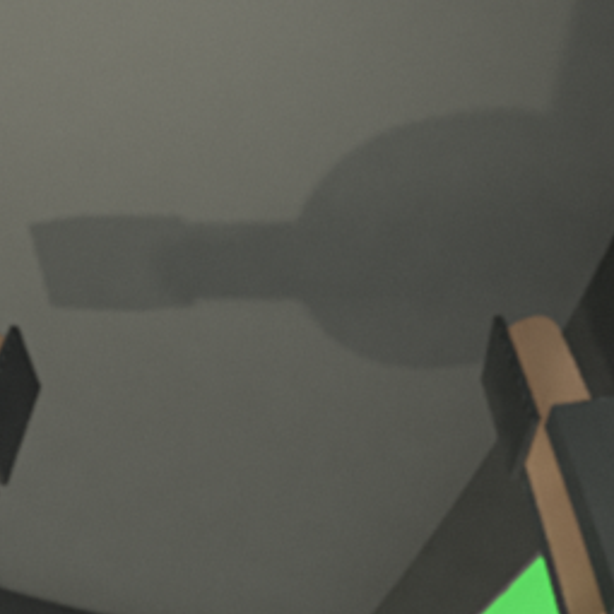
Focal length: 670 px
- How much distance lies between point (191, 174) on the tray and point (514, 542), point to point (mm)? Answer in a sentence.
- I'd say 122 mm.
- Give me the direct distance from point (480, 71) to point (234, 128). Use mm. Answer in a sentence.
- I get 49 mm.
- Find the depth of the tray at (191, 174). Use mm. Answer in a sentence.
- It's 133 mm away.
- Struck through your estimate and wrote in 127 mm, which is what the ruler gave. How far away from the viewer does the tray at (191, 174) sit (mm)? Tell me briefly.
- Using the given value, 127 mm.
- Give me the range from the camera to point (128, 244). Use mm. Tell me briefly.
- 138 mm.
